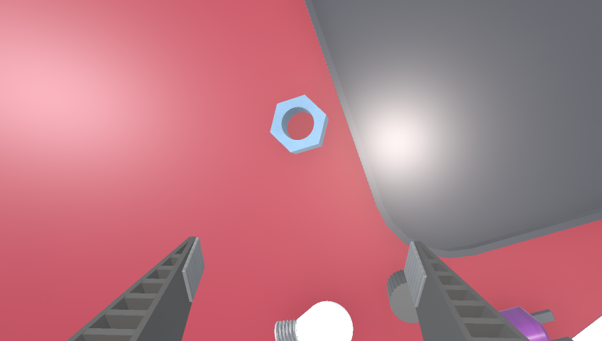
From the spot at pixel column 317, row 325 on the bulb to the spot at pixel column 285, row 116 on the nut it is 0.153 m.
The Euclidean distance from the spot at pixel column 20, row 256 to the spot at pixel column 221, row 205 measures 0.208 m.
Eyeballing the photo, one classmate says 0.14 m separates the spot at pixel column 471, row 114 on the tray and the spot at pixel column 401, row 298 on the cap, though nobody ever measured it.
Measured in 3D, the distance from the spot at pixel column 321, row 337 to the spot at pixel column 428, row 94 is 0.191 m.
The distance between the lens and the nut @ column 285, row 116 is 0.261 m.
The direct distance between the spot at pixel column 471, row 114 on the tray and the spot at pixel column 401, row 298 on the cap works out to 0.141 m.
